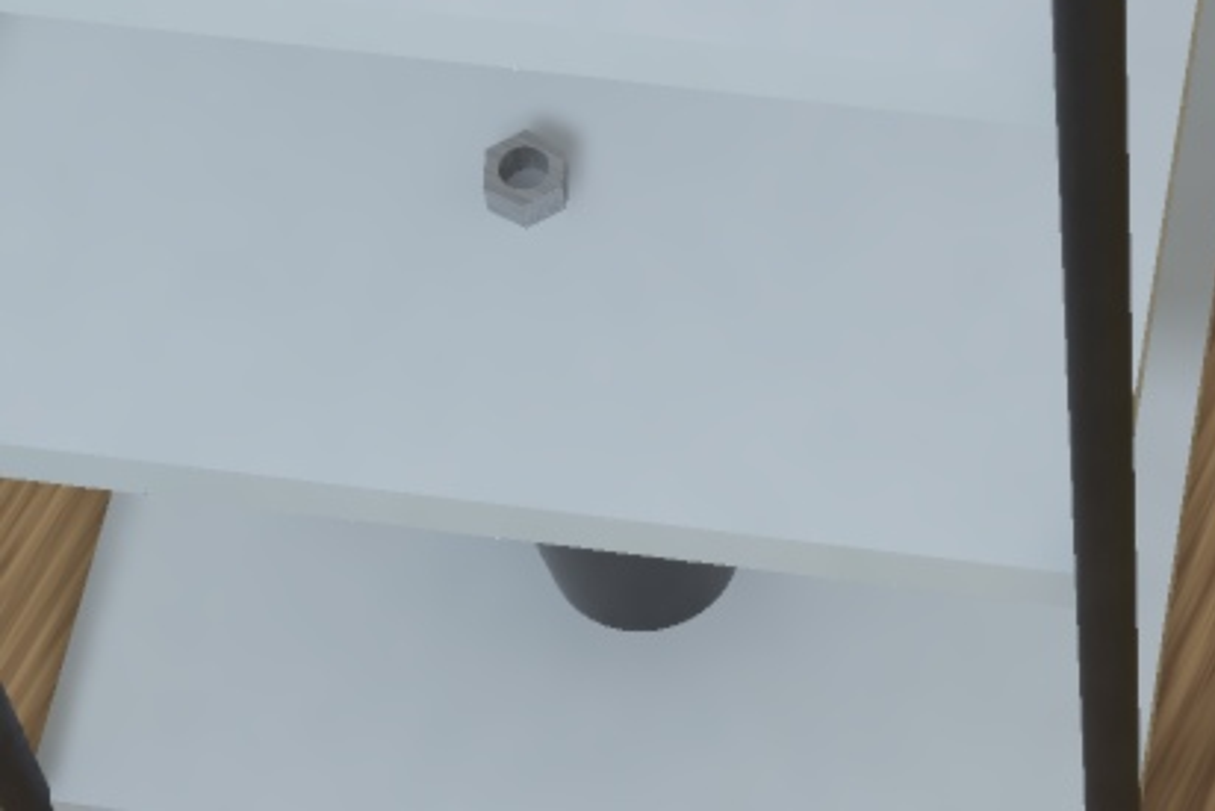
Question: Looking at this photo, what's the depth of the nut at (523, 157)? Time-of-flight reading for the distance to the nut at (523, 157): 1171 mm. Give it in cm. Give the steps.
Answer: Depth ≈ 117.1 cm (your figure)
So the depth is 117.1 cm.
